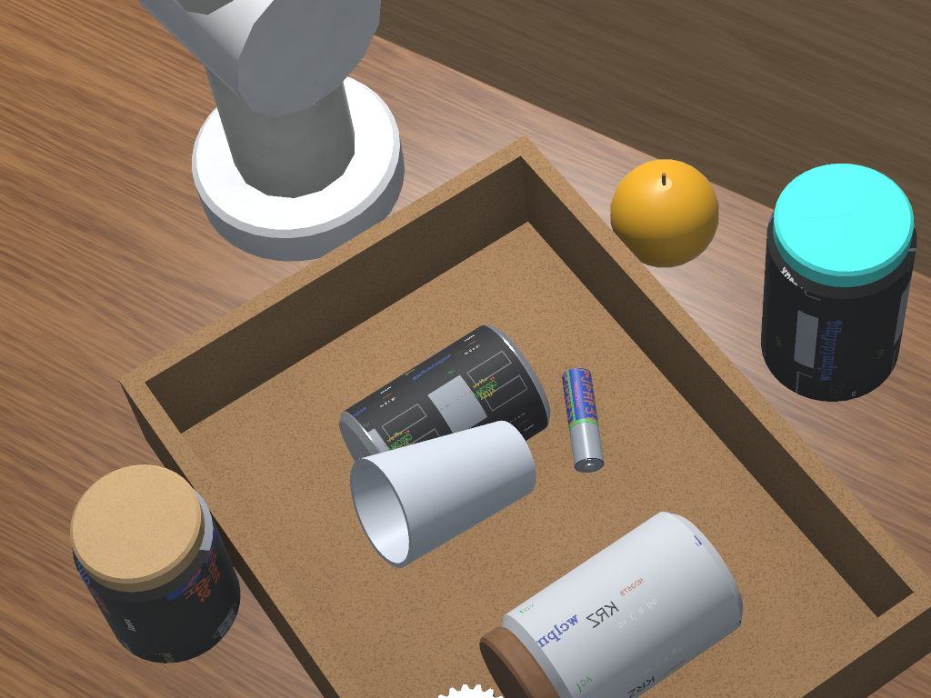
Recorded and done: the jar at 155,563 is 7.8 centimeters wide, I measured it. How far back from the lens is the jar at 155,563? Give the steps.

True size ~ 7.8 cm (your figure)
Opposite edges: (94, 597), (217, 529)
Size in the image = sqrt((217 - 94)**2 + (597 - 529)**2) = 141 px
Focal length ~ 2060 px
Distance = focal length * true size / size in the image = 2060 * 7.8 / 141 = 114.0 cm
